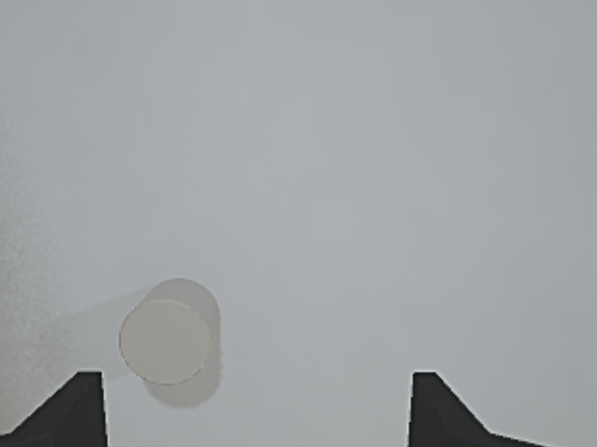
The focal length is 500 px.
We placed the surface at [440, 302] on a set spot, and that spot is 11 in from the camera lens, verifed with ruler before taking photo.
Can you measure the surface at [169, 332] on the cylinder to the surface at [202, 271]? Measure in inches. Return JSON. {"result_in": 2}
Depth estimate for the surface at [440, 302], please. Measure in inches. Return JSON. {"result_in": 11}
